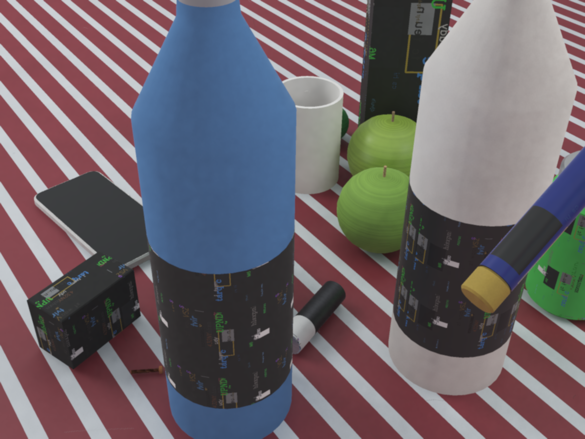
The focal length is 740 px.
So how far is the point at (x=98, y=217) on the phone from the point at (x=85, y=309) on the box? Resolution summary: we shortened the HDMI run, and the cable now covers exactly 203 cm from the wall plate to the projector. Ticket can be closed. 16.9 cm
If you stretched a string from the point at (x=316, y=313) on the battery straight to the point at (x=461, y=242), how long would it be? 15.9 cm
